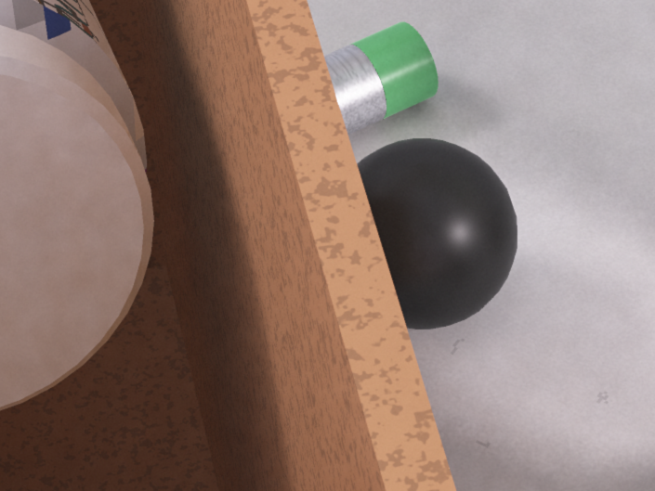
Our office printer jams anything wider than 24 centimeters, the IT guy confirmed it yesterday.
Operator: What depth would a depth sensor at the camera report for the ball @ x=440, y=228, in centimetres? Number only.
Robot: 62.1
